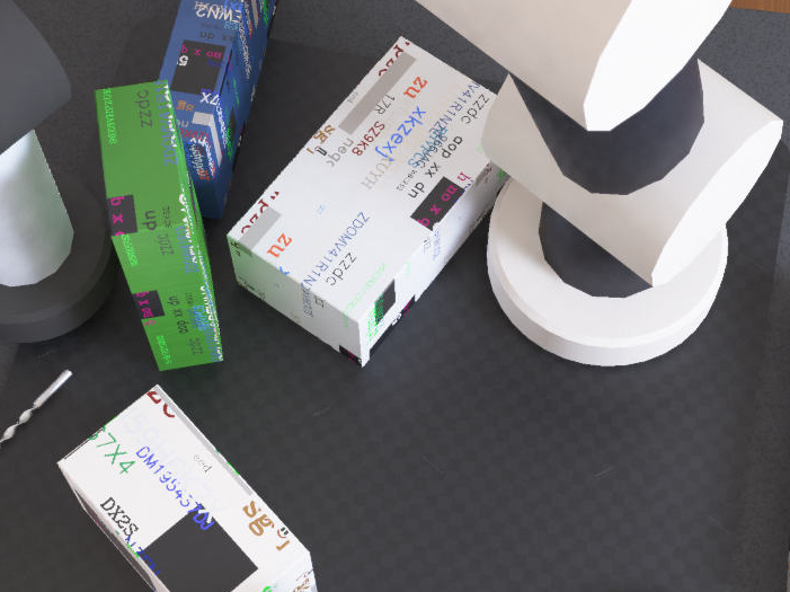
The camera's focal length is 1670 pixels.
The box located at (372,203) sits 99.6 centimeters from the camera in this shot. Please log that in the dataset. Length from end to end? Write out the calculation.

Depth = 99.6 cm, as given
Edge pixels: (283, 314), (473, 80)
Apparent size = √((473 − 283)² + (314 − 80)²) = 301 px
Real size = depth × apparent size / focal length = 99.6 × 301 / 1670 = 18.0 cm
